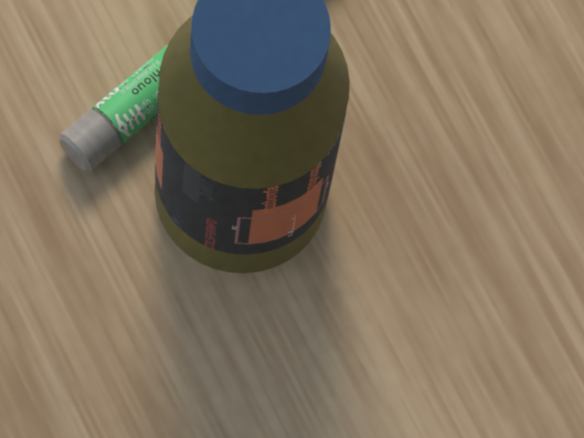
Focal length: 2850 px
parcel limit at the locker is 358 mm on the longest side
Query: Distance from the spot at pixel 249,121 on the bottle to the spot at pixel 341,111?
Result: Taking depth into account, the spot at pixel 249,121 on the bottle and the spot at pixel 341,111 are 27 mm apart.
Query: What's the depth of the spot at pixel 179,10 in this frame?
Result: The distance from the camera to the spot at pixel 179,10 is 725 mm.
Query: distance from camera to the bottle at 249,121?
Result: The bottle at 249,121 has a depth from the camera of 622 mm.
